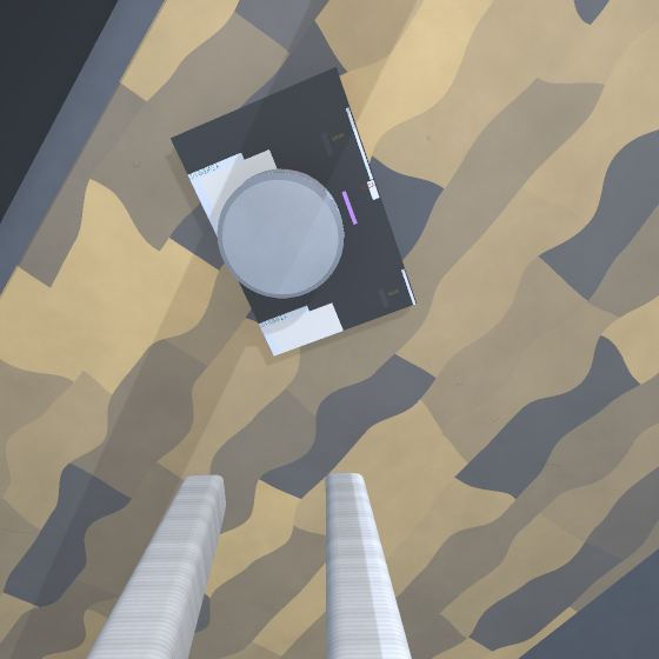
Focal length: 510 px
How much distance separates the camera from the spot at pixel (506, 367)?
43.4 cm
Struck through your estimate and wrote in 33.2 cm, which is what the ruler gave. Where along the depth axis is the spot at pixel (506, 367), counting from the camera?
33.2 cm
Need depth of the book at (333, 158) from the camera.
27.2 cm
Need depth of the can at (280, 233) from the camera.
26 cm
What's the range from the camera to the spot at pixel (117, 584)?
39.4 cm
